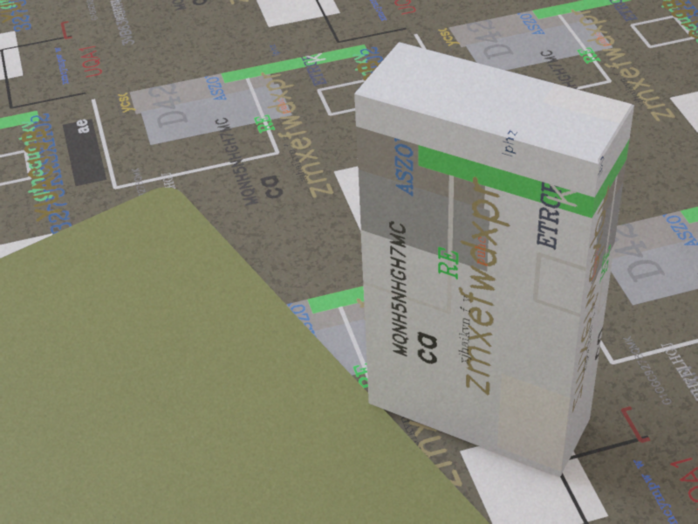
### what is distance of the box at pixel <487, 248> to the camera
~0.479 m.

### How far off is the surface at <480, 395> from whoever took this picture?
~0.538 m.

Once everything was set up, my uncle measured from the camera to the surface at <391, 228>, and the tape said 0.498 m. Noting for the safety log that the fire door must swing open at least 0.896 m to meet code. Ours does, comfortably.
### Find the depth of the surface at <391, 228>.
0.498 m.

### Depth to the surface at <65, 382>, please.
~0.6 m.

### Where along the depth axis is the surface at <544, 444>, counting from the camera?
~0.538 m.

